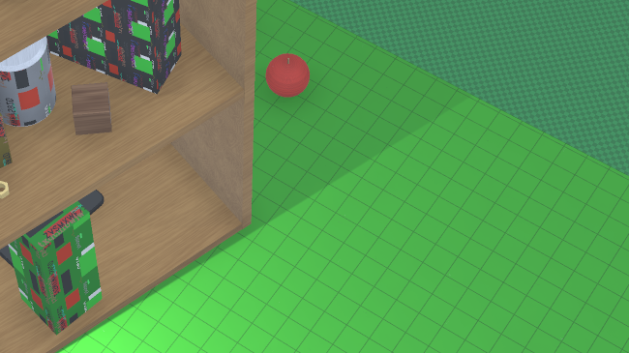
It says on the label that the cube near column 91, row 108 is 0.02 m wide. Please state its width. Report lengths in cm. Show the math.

Physical span ≈ 2.0 cm (as stated)
No estimate is needed, so the answer is 2.0 cm.
